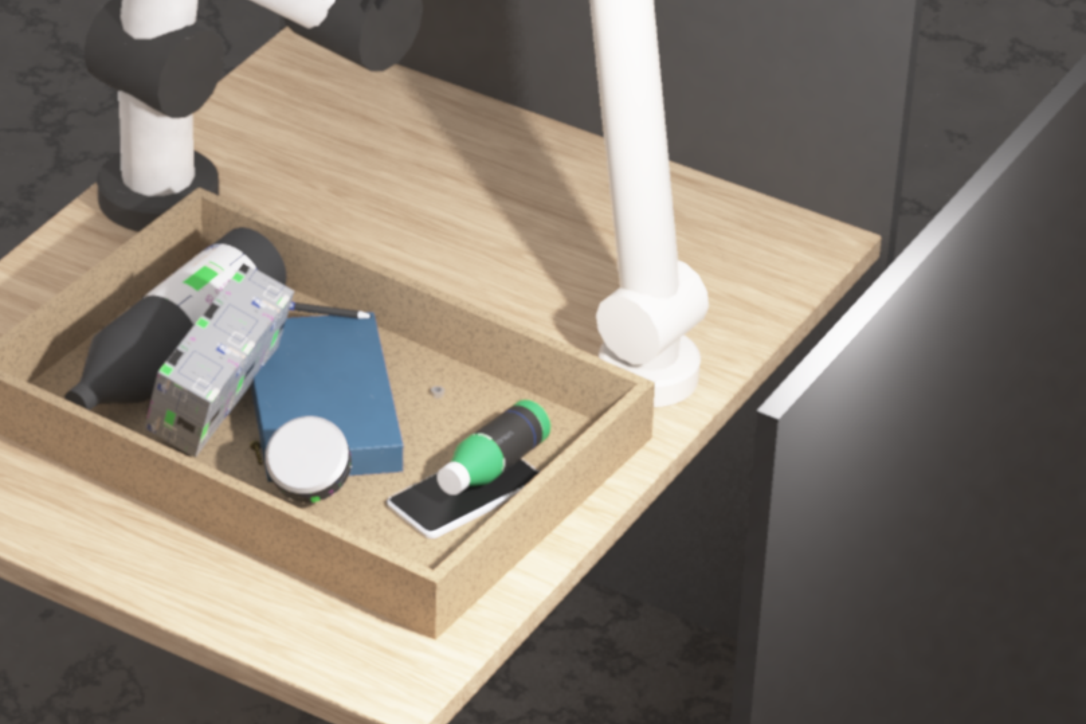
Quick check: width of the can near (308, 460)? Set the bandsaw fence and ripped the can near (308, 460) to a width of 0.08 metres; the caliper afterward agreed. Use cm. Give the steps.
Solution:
Actual size = 8.0 cm (given)
Answer: 8.0 cm
